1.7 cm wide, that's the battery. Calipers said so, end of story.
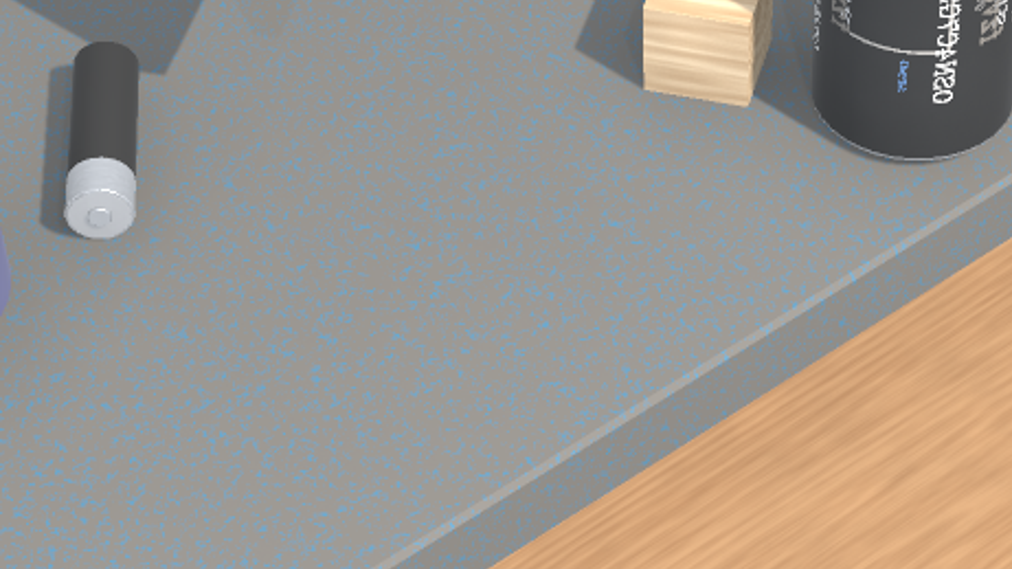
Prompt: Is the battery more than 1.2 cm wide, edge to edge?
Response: Yes

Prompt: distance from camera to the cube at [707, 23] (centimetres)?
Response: 75.8

